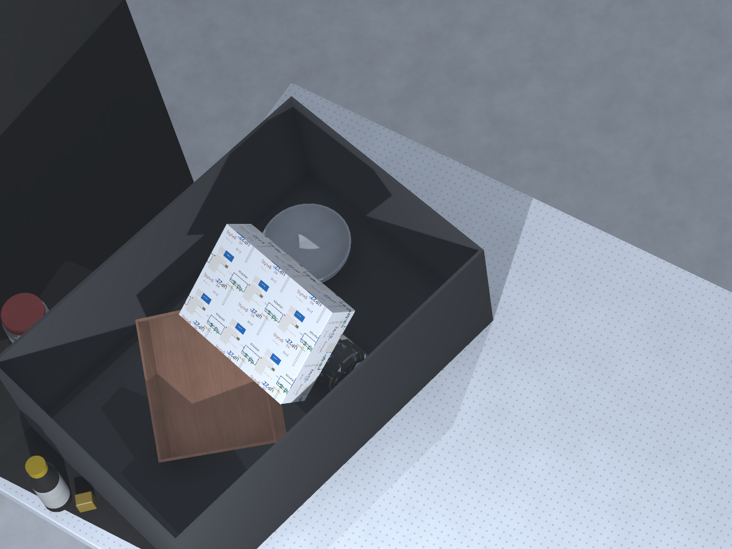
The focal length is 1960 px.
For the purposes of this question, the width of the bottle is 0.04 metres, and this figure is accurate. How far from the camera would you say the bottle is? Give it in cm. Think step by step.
Actual span = 4.0 cm (as stated)
Edge pixels: (34, 492), (60, 475)
Apparent span = √((60 - 34)² + (492 - 475)²) = 31 px
Distance = focal length × actual span / apparent span = 1960 × 4.0 / 31 = 252.9 cm
